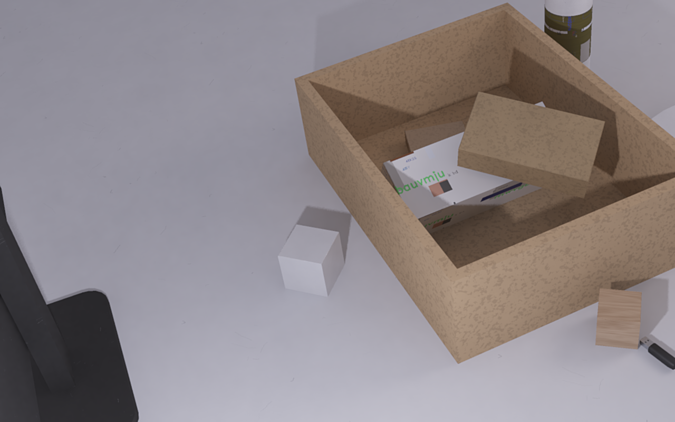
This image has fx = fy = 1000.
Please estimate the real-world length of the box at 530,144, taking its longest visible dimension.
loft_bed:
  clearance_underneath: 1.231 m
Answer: around 0.141 m
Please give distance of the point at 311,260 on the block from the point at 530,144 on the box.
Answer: around 0.267 m
